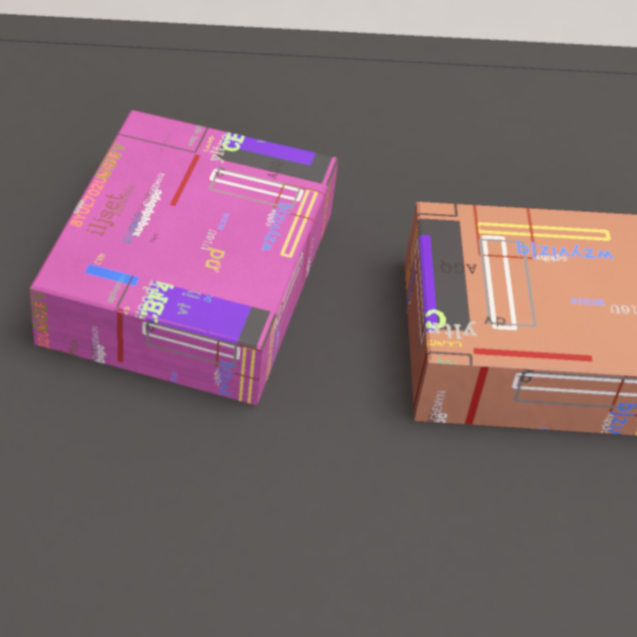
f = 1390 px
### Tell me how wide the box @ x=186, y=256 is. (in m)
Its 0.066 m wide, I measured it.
0.066

